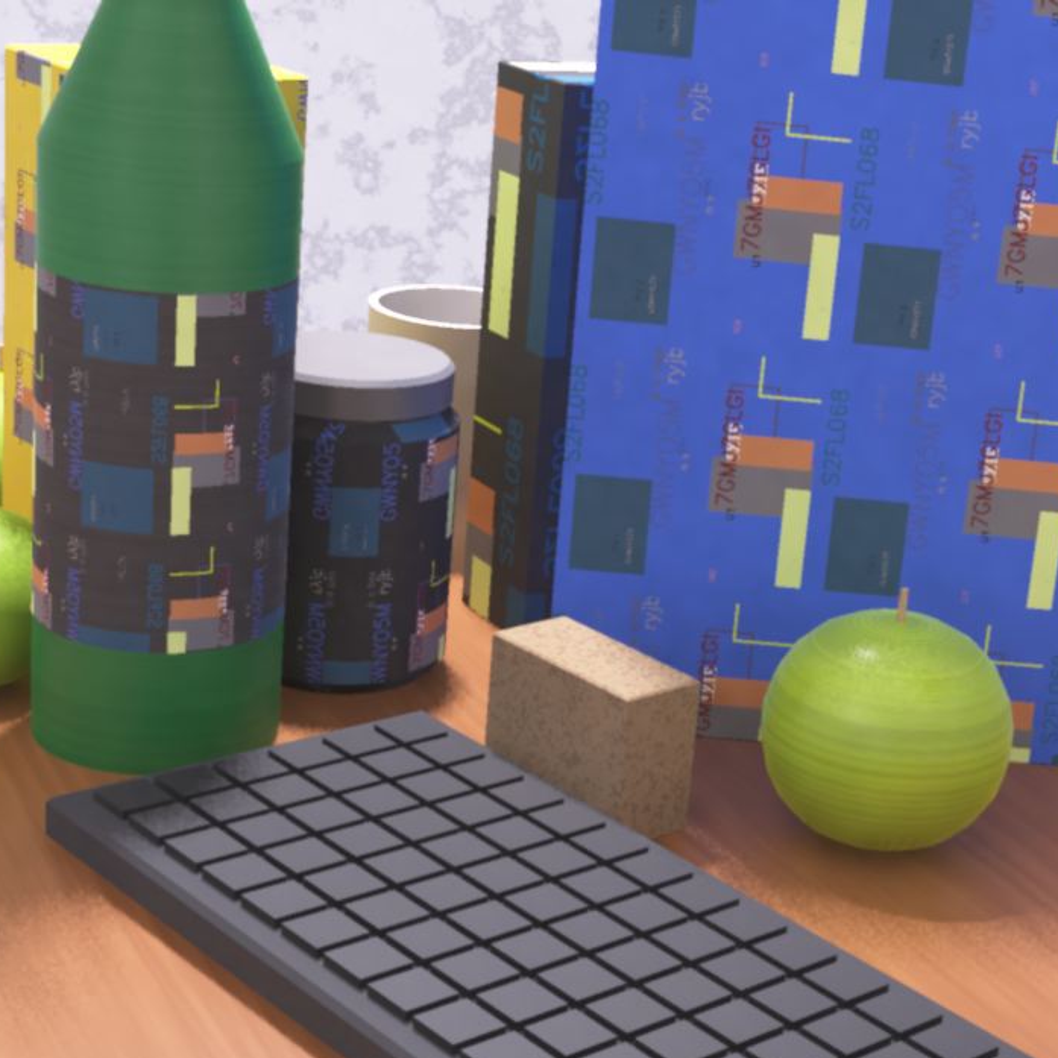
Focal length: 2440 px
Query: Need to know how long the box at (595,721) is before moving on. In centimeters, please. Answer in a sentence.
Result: It's about 7 centimetres long.
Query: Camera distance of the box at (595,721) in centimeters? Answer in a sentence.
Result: I'd say 72 centimetres.
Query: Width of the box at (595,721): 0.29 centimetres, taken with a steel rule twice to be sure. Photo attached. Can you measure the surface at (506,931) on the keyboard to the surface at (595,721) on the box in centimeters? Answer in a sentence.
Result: I'd say 10 centimetres.
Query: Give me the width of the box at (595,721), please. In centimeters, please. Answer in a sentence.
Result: Roughly 4.7 centimetres. The 0.29 centimetres figure must have the wrong number or unit.
